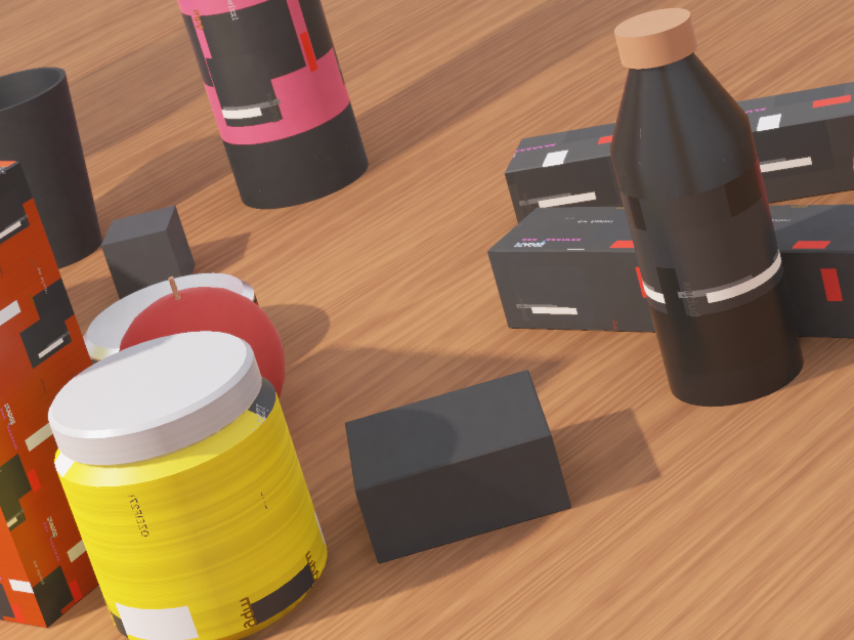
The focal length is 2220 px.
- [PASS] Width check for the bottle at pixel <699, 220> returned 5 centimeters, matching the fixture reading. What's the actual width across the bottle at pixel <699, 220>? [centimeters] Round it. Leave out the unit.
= 5
